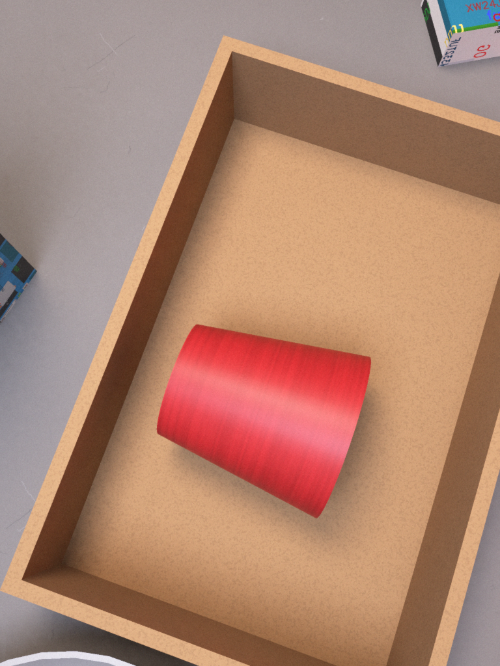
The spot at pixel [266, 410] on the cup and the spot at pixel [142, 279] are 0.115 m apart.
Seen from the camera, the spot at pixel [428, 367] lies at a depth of 0.528 m.
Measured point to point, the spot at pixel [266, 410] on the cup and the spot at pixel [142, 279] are 0.115 m apart.
